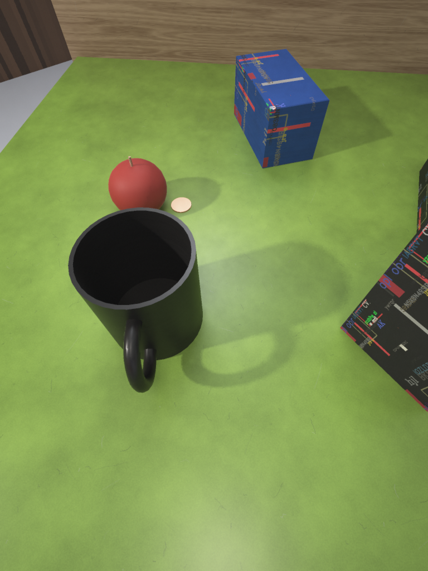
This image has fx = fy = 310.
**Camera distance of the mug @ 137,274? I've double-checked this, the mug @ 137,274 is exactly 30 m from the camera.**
That 30 m doesn't fit this picture. I'd estimate 0.285 m.

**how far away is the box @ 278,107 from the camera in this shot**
0.325 m

